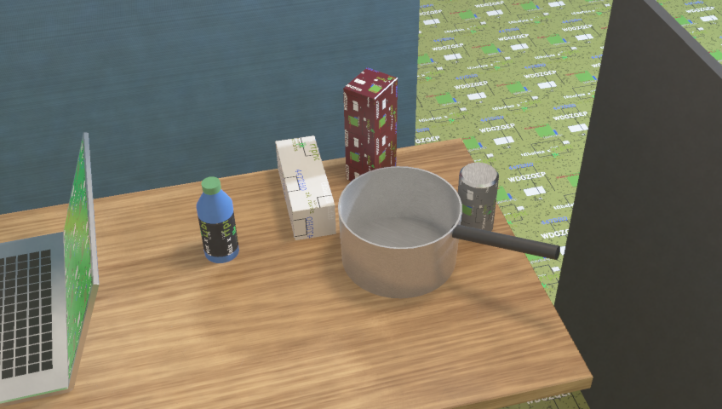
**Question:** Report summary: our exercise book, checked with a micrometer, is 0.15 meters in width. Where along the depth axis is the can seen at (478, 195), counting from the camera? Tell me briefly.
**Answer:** It's 1.48 meters away.

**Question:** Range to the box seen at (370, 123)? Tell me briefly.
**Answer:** The camera is 1.55 meters from the box seen at (370, 123).

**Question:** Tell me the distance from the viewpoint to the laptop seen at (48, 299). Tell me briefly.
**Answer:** About 1.44 meters.

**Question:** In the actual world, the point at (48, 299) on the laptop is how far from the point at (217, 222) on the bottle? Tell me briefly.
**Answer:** About 0.3 meters.

